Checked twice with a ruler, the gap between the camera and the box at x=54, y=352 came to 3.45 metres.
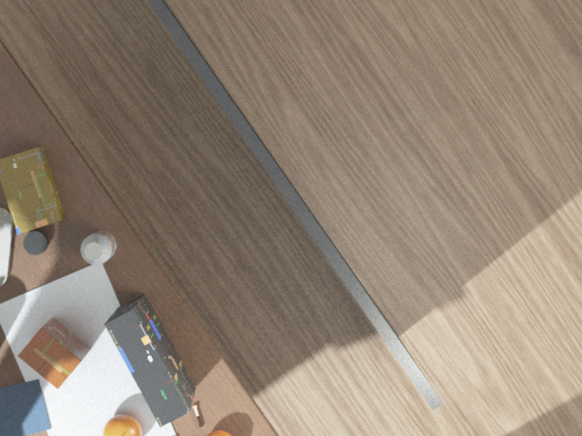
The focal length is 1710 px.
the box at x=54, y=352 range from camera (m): 3.45
